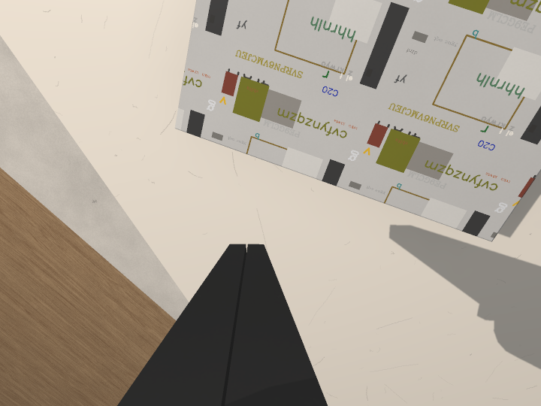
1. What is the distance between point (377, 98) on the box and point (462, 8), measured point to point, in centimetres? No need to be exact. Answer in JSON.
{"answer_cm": 4}
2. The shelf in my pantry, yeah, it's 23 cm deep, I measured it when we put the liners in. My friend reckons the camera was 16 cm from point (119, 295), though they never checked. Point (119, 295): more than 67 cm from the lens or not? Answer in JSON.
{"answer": true}
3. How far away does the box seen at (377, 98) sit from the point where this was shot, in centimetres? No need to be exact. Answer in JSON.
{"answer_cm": 19}
